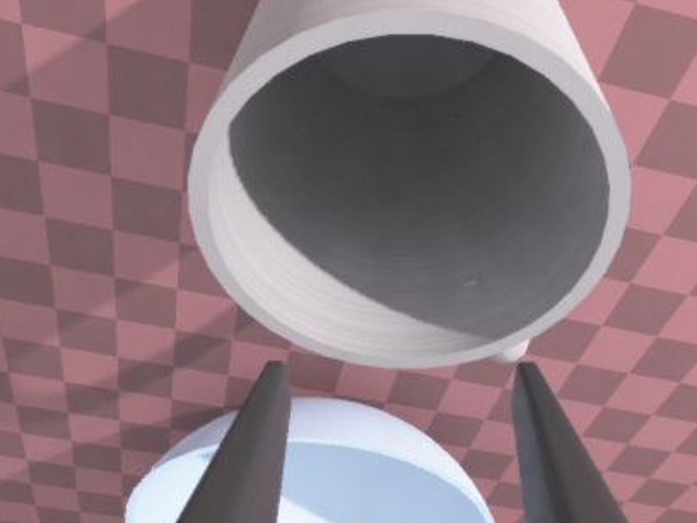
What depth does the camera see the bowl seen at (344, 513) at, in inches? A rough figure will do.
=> Maybe 14 inches.
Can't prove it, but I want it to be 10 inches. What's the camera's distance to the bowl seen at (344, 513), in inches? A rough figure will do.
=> It's roughly 14 inches from the lens.
